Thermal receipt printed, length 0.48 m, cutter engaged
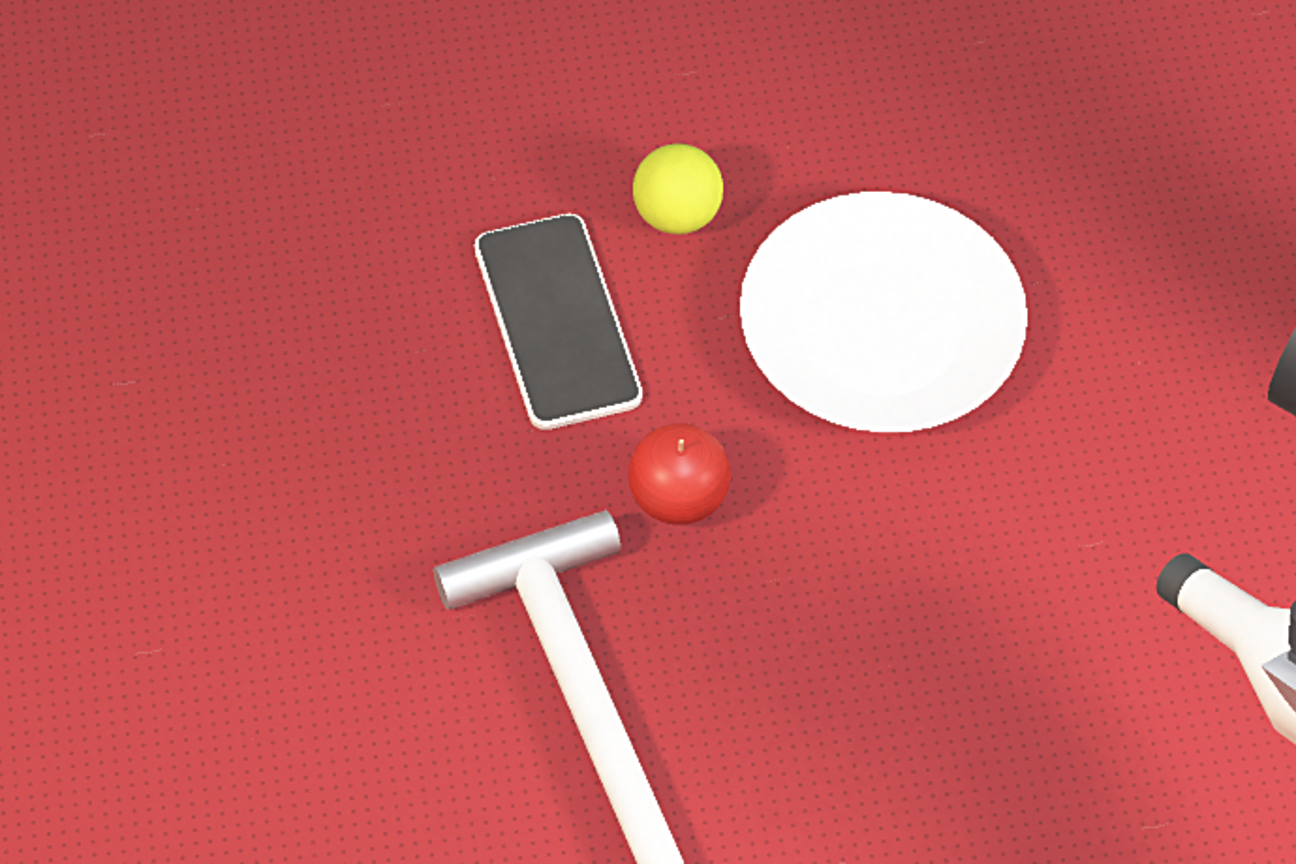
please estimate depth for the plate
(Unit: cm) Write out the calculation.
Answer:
Real size ≈ 17.5 cm
Edge pixels: (743, 296), (1025, 327)
Size in the image = √((1025 − 743)² + (327 − 296)²) = 284 px
Focal length ≈ 4110 px
Depth = focal length × real size / size in the image = 4110 × 17.5 / 284 = 253.3 cm
